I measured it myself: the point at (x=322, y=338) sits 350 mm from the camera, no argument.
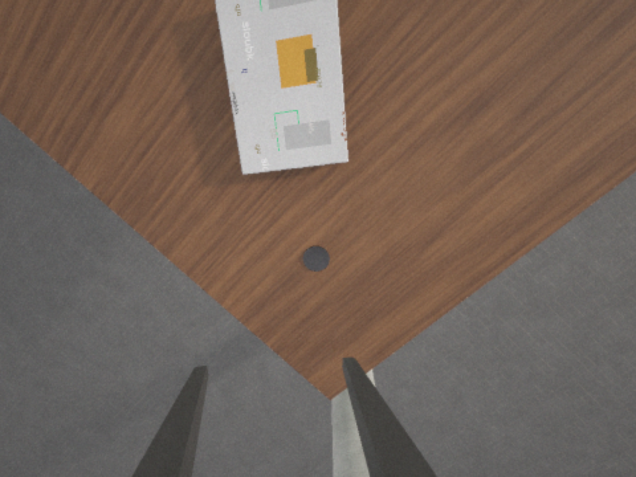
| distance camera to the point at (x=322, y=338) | 350 mm. |
